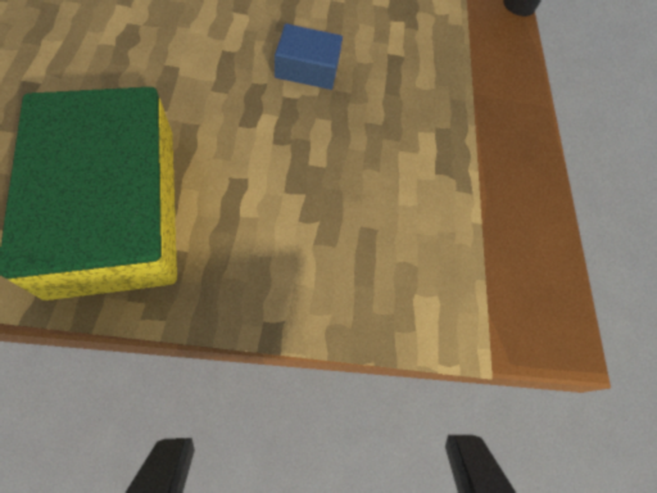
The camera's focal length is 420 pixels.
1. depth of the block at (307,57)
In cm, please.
27.5 centimeters.
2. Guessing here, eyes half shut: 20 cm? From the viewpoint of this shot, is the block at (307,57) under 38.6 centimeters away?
Yes.
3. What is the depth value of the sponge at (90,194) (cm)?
20 centimeters.
